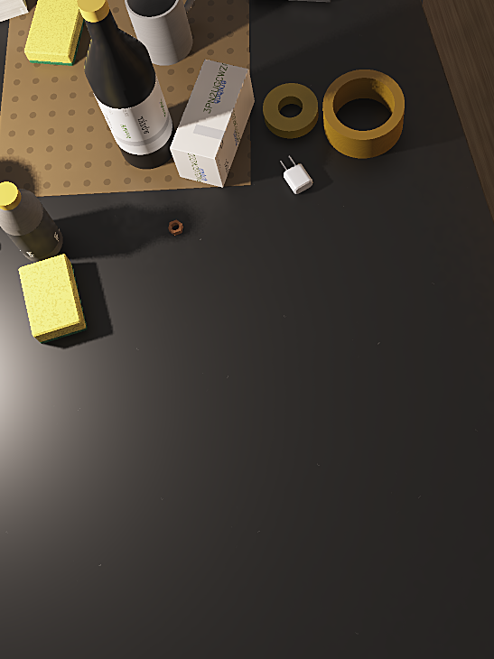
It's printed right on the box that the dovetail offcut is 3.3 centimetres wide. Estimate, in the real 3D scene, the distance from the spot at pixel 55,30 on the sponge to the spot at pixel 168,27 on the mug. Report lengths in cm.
Approximately 18 centimetres.
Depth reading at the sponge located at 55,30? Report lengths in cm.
Approximately 129 centimetres.
